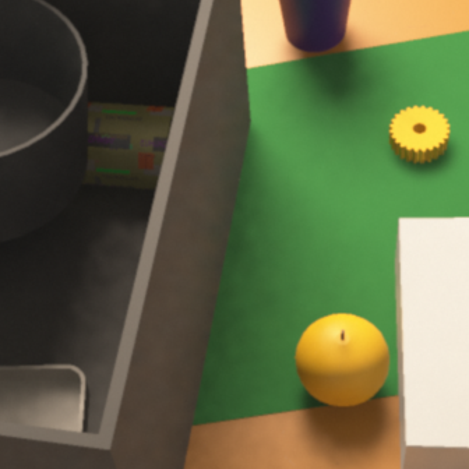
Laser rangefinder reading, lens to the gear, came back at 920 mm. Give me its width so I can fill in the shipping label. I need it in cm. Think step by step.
Distance = 92.0 cm (from the question)
Edges: (390, 134), (448, 134)
Size in the image = 448 - 390 = 58 px
Focal length: about 1180 px
Physical size = distance * size in the image / focal length = 92.0 * 58 / 1180 = 4.5 cm
